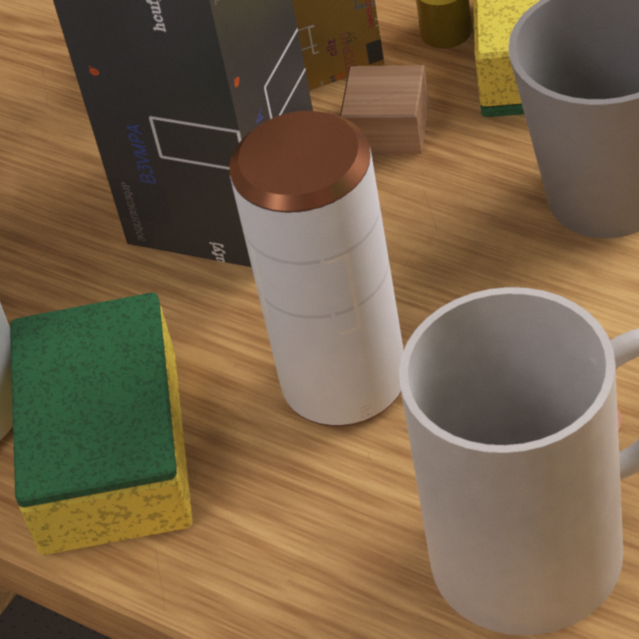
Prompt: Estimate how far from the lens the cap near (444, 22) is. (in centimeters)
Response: 94.5 centimetres

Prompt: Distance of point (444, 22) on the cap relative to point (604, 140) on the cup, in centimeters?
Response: 16.7 centimetres

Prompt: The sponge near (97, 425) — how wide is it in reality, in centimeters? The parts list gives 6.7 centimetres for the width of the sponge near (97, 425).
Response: 6.7 centimetres

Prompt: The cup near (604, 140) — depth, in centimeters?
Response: 80 centimetres

